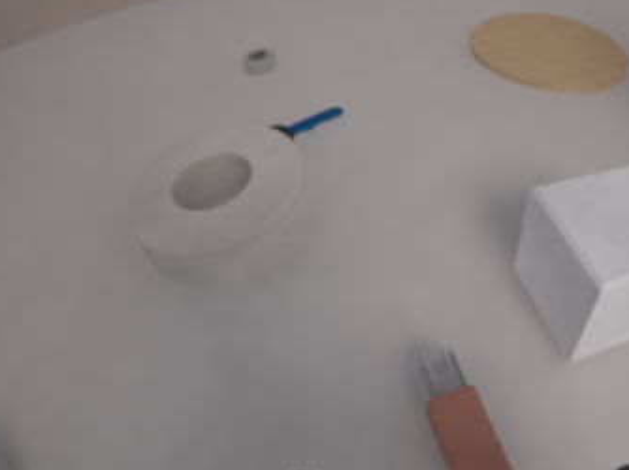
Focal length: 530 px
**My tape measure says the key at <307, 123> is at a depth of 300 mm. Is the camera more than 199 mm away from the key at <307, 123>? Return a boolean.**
true

